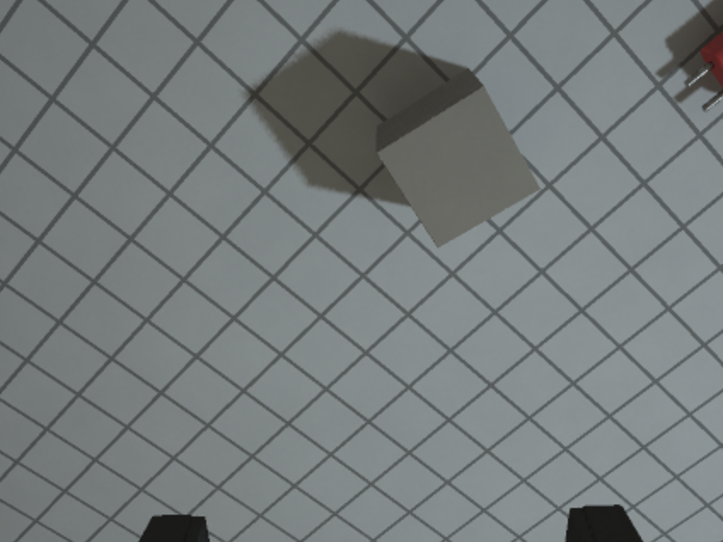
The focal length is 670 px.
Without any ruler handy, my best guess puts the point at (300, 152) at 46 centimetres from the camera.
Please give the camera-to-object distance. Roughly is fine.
41 centimetres
